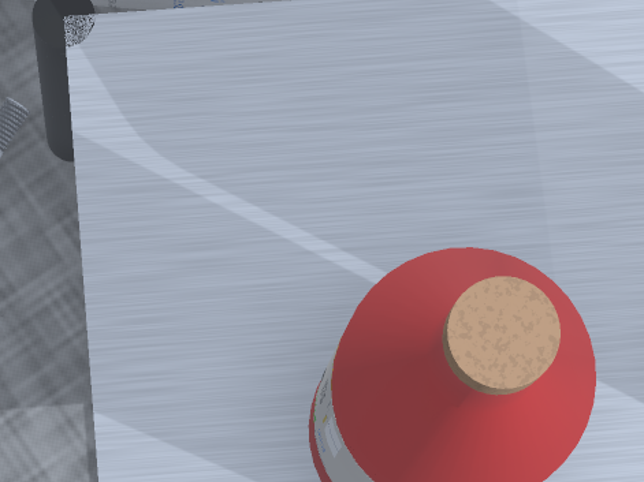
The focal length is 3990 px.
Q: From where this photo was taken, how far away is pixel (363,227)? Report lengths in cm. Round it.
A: 136 cm
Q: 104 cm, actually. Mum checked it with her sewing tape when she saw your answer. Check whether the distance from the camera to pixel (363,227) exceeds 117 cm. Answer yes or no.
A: No
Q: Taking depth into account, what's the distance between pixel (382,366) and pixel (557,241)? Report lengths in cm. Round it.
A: 18 cm
